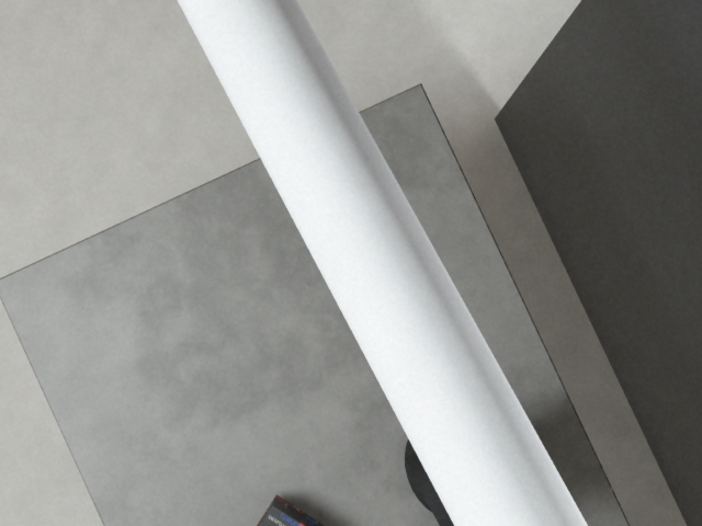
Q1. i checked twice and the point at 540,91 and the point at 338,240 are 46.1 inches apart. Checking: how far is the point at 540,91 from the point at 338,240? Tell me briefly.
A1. Based on your figure, 46.1 inches.

